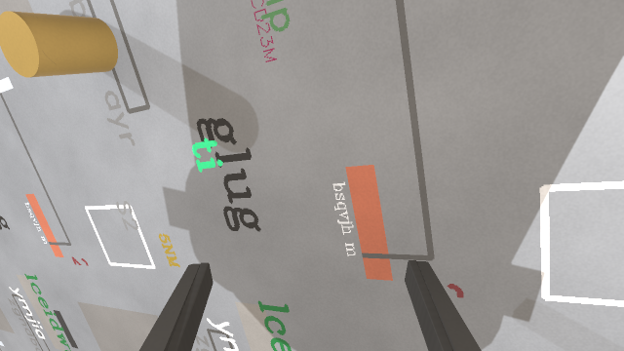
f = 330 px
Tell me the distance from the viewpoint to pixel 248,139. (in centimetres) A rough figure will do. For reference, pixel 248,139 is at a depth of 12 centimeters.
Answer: 12
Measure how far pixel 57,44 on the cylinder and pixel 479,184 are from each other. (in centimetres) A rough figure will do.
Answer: 14
